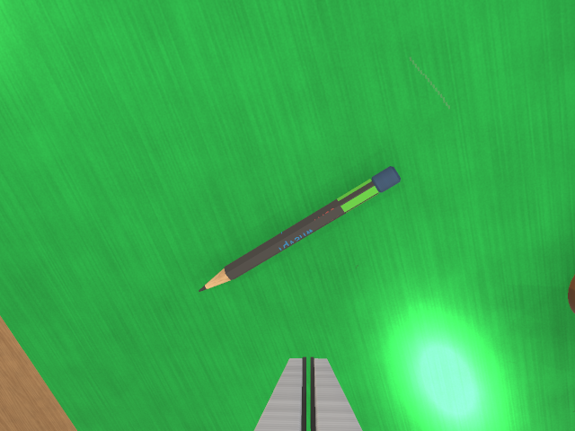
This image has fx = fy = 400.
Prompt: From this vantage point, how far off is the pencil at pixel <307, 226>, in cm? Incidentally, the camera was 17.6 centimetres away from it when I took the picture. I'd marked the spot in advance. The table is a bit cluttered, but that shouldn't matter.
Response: 17.6 cm.

